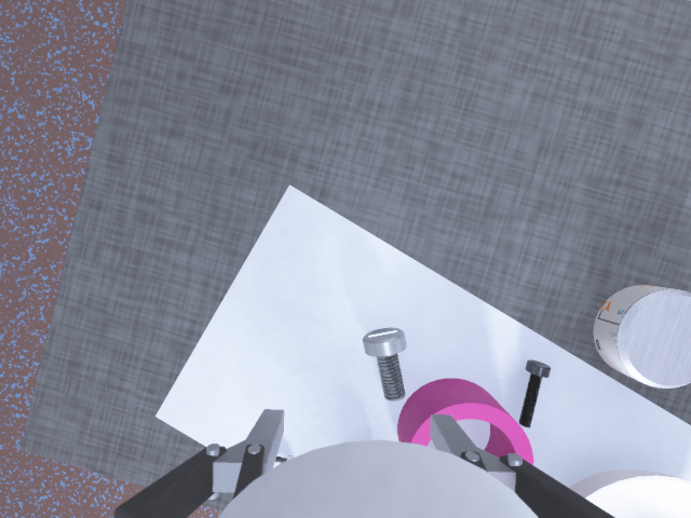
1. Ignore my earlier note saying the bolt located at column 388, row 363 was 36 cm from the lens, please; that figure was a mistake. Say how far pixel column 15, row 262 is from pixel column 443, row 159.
144.1 cm
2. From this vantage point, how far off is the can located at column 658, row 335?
28.2 cm
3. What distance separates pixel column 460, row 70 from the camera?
30.2 cm
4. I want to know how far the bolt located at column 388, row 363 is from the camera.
28.9 cm
